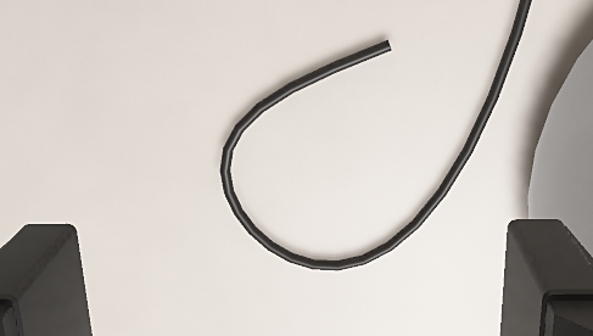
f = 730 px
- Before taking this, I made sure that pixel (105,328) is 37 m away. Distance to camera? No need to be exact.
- Roughly 37 cm. The 37 m figure must have the wrong number or unit.
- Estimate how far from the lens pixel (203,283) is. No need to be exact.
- 36 cm
